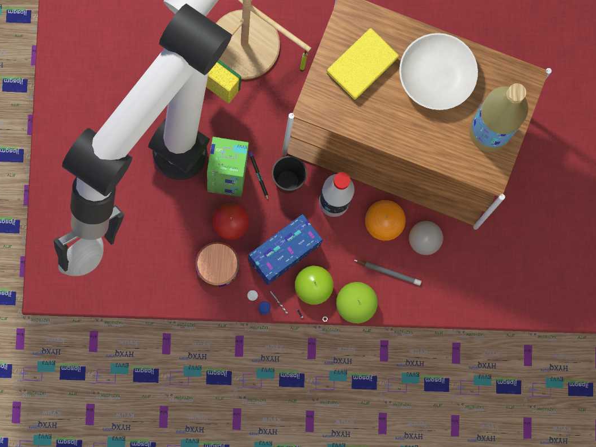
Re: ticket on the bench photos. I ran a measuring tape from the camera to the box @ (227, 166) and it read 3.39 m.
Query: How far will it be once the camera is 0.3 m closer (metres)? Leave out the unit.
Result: 3.09
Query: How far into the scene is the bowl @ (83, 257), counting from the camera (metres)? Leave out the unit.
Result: 3.29
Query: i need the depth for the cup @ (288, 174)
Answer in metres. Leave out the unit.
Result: 3.6
